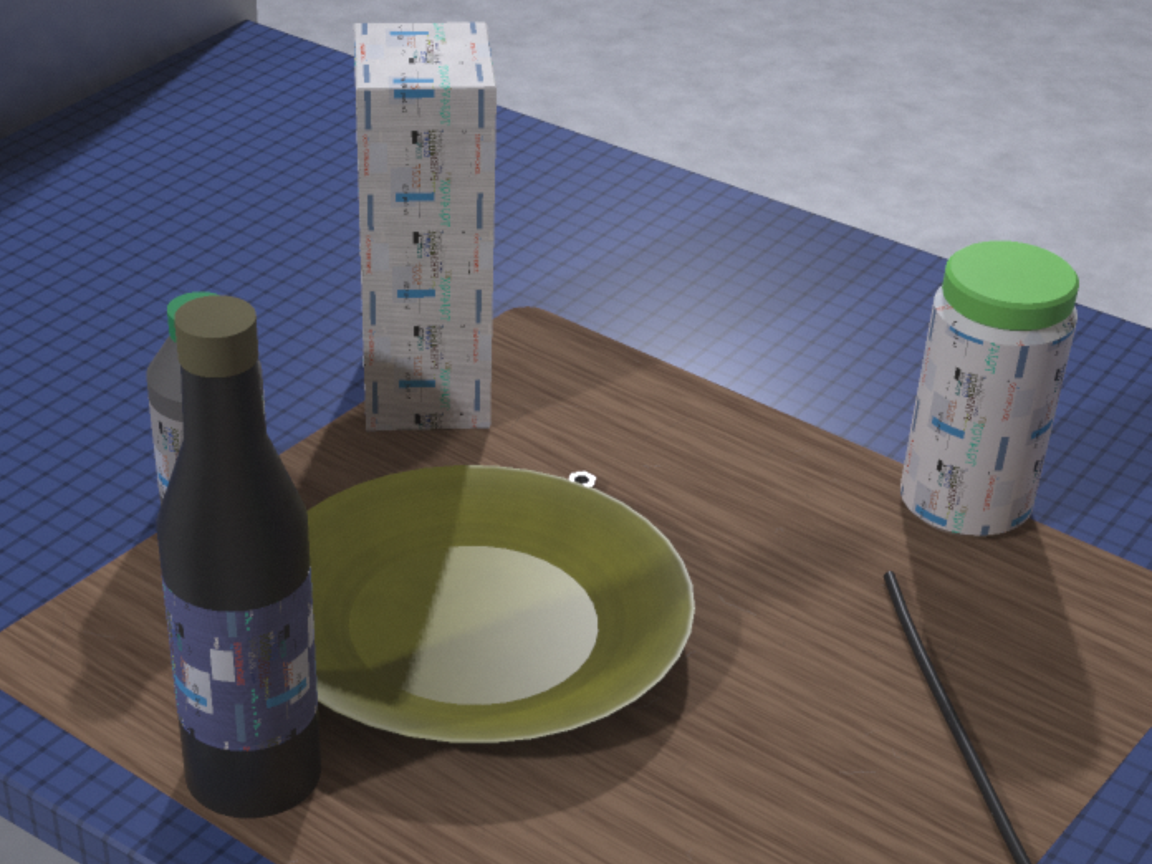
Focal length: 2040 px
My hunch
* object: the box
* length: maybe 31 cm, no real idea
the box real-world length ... 20.9 cm
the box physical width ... 6.6 cm
